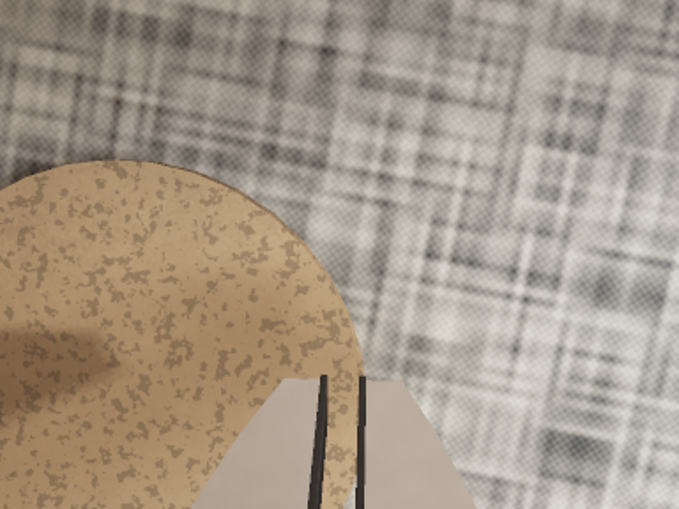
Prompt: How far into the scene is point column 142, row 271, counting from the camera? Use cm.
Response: 14.2cm.

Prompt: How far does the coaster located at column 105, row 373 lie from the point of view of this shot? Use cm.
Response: 14.5cm.

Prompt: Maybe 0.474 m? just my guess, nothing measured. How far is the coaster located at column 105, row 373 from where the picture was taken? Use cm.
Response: 14.5cm.

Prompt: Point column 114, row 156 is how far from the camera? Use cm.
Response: 14.4cm.

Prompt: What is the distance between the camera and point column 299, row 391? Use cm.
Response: 10.1cm.

